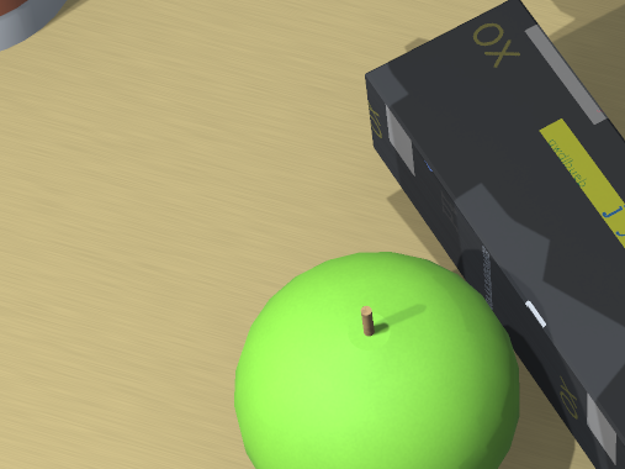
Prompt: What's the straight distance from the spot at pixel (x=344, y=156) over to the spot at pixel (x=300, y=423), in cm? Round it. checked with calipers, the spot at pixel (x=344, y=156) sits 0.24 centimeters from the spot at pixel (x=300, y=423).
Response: 0.24 centimeters can't be right. It looks like about 12 centimeters.

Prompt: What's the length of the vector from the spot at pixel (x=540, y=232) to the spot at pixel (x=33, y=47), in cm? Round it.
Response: approximately 16 centimeters

